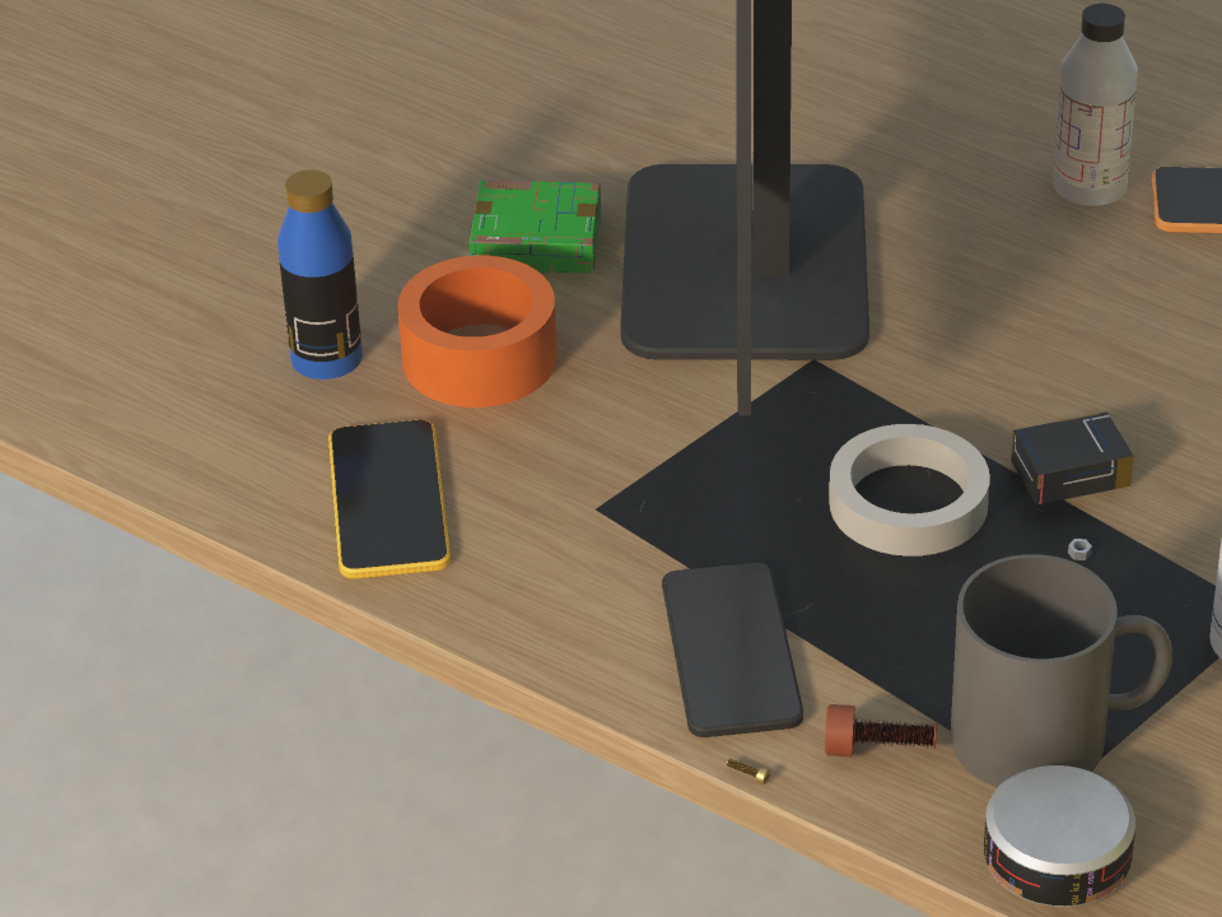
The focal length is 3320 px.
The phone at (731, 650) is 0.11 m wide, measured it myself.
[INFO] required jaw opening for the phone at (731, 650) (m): 0.11
